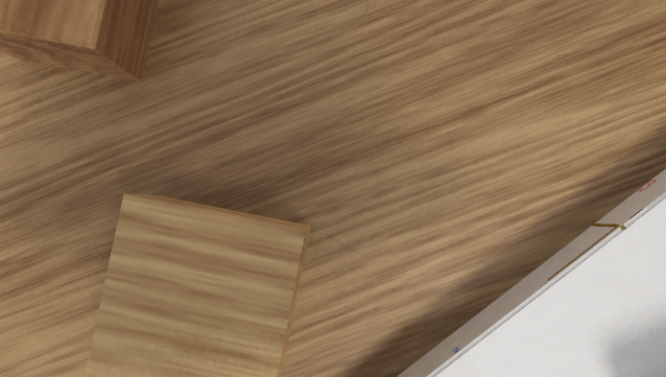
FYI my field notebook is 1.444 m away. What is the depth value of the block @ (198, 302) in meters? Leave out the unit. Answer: 0.152
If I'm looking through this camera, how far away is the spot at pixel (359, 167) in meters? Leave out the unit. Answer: 0.19
